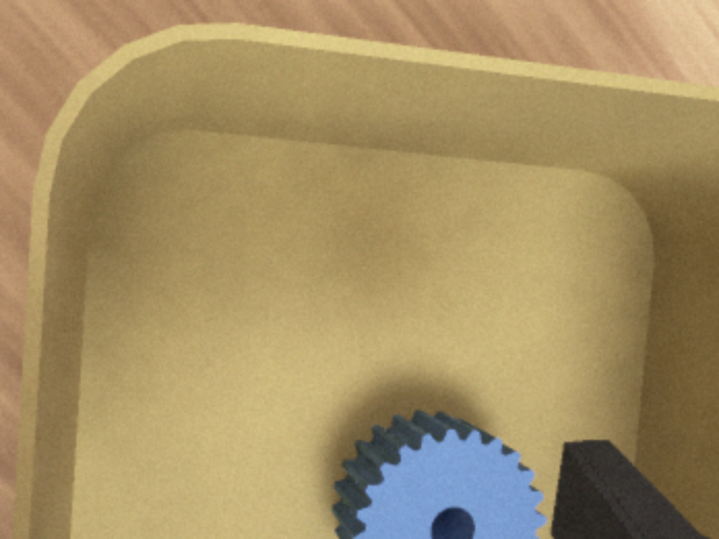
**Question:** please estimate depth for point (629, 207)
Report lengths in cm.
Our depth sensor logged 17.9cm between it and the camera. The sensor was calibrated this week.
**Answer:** 17.9

